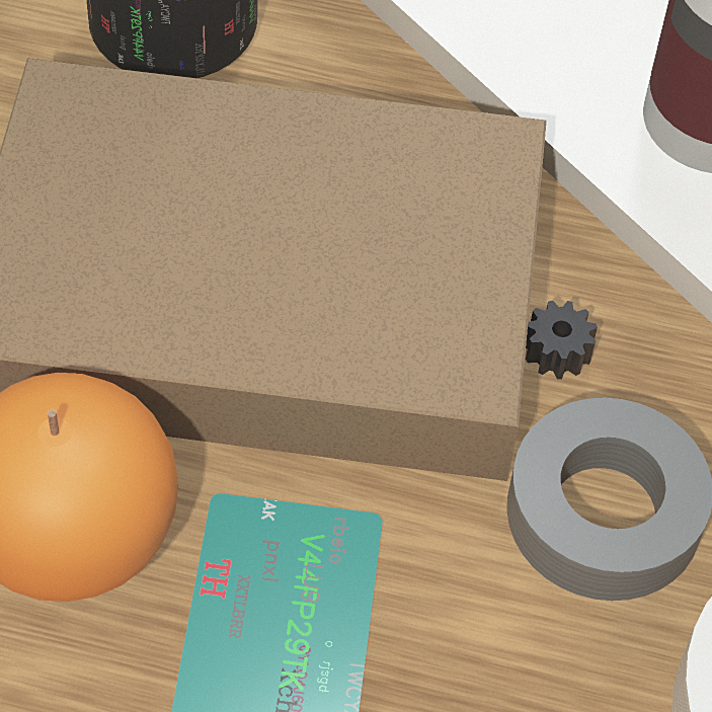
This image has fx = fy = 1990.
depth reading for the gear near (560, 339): 0.64 m
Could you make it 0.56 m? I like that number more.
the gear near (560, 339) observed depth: 0.64 m
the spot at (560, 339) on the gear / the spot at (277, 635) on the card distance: 0.14 m
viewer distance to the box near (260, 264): 0.63 m
